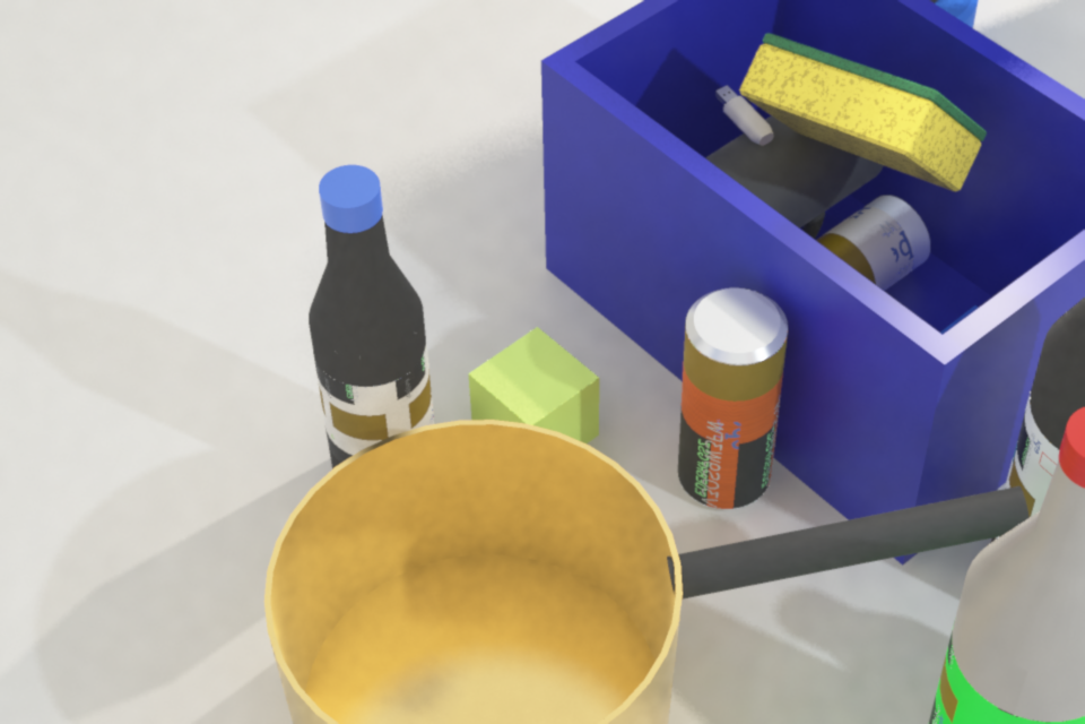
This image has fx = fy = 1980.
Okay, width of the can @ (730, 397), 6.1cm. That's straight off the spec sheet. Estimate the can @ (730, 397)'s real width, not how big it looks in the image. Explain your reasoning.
True span = 6.1 cm (given)
Answer: 6.1 cm
